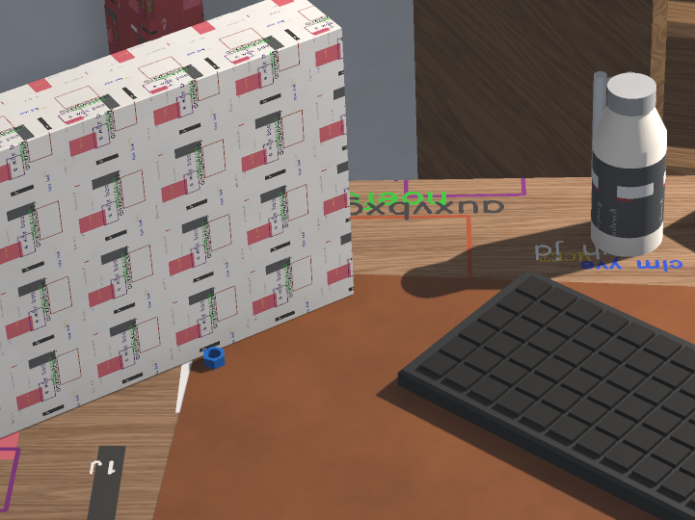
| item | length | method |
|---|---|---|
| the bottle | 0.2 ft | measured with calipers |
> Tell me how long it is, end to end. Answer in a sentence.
That's given as 0.2 ft.
